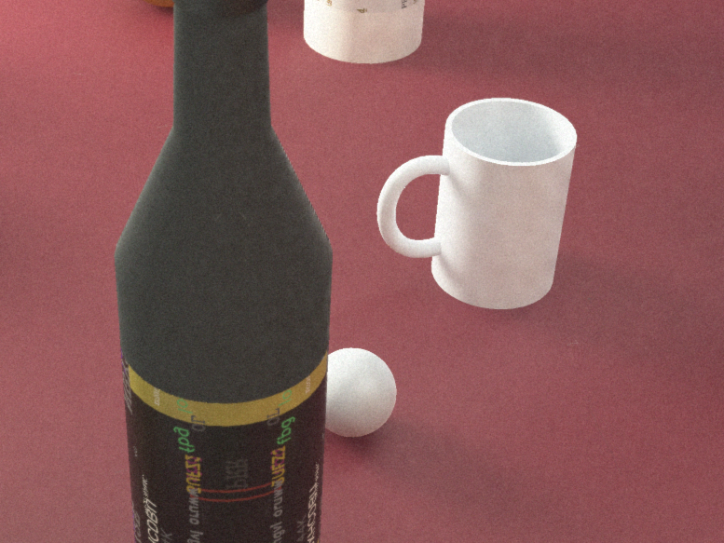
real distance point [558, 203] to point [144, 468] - 31.3cm
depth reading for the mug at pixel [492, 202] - 71cm
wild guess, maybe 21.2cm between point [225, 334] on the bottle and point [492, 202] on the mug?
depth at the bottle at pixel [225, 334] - 44.2cm
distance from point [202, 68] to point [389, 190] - 31.8cm
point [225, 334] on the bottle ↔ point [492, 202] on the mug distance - 29.7cm
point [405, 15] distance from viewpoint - 96.1cm
